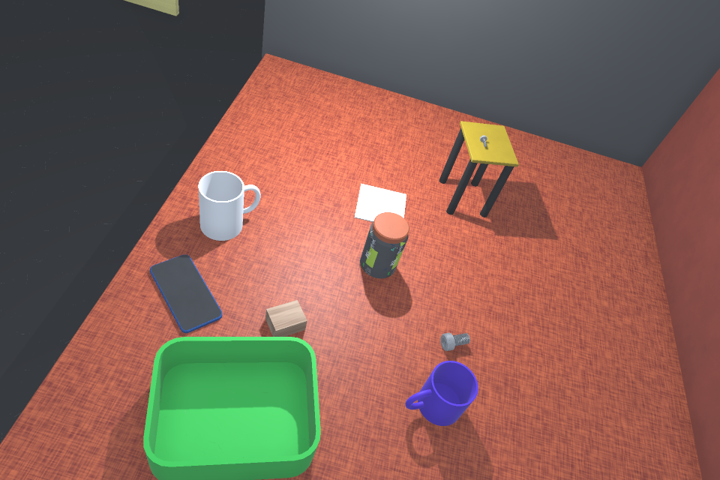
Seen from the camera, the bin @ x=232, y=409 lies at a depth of 84.1 centimeters.
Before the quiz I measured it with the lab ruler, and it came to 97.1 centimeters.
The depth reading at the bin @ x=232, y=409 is 97.1 centimeters.
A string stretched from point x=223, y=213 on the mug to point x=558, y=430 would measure 80.1 centimeters.
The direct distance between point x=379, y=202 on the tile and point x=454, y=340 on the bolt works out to 42.1 centimeters.
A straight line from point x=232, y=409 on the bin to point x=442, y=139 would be 98.4 centimeters long.
